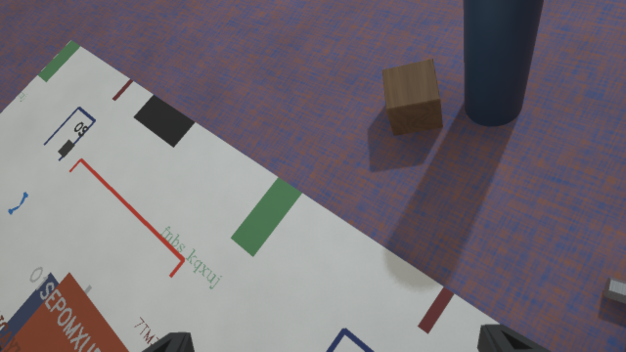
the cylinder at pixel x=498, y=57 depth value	0.163 m
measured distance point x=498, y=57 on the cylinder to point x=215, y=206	0.165 m
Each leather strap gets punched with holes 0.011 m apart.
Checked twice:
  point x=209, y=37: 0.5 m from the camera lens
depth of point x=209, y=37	0.5 m
